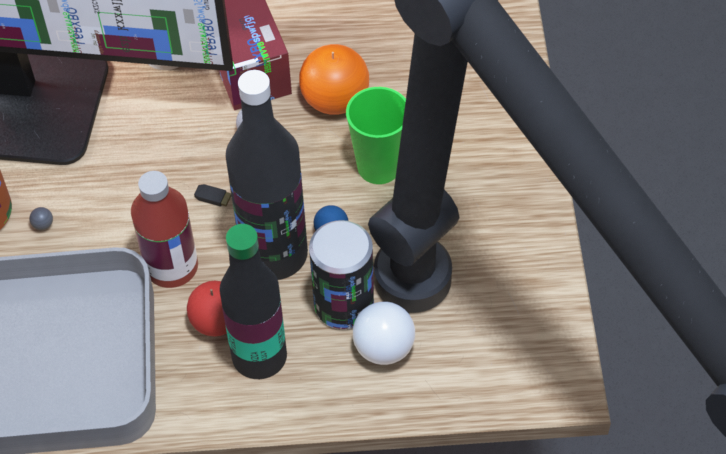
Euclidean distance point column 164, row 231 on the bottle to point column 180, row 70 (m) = 0.3
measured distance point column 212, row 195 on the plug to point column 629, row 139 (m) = 1.4
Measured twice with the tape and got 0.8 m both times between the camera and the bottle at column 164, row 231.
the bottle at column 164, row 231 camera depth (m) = 0.8
